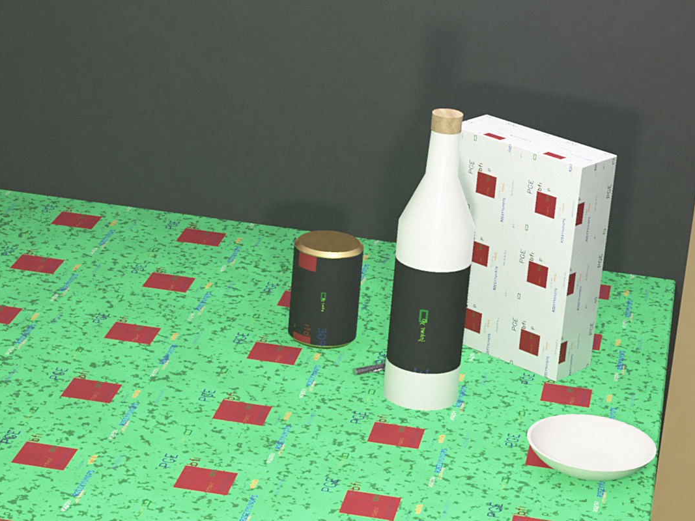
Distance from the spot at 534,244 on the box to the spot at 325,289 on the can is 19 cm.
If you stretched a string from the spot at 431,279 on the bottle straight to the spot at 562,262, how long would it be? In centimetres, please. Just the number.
15
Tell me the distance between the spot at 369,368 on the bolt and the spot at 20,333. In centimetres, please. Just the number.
31
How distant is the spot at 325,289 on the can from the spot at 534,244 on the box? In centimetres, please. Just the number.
19
